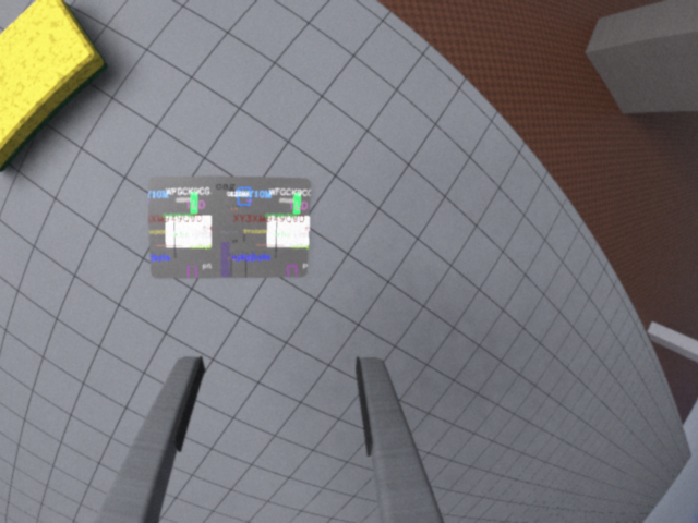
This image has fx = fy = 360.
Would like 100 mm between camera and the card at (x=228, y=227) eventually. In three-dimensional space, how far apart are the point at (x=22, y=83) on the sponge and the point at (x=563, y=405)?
approximately 490 mm
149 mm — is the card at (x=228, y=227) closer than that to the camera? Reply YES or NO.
NO
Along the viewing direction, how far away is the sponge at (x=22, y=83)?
approximately 110 mm
